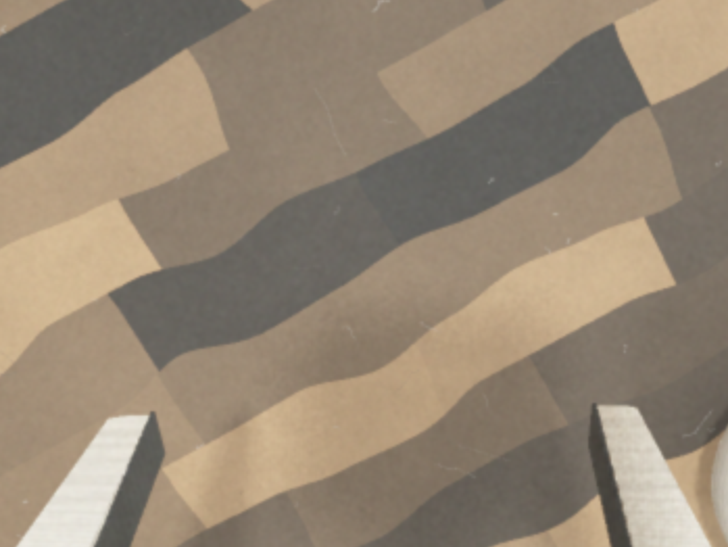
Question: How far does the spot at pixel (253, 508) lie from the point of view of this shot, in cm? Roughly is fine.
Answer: 24 cm

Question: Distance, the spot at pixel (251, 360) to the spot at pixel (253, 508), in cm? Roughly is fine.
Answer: 4 cm

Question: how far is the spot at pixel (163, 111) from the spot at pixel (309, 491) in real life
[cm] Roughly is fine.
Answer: 11 cm

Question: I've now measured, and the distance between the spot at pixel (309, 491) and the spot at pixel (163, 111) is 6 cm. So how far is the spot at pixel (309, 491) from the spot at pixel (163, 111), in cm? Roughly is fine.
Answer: 6 cm

